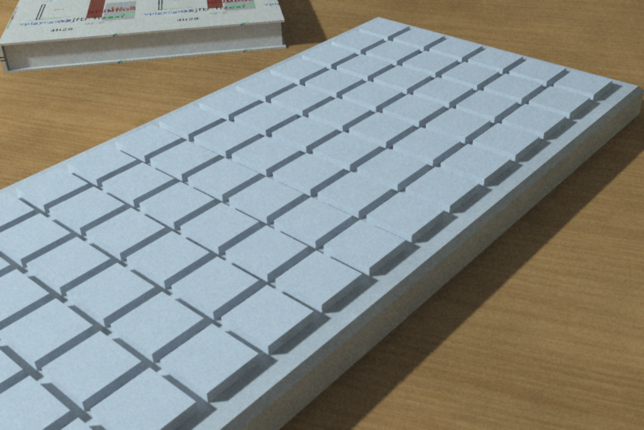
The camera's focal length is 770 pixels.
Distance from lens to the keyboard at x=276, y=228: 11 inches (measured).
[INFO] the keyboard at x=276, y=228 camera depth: 11 inches.
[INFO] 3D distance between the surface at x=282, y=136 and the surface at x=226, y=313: 4 inches.
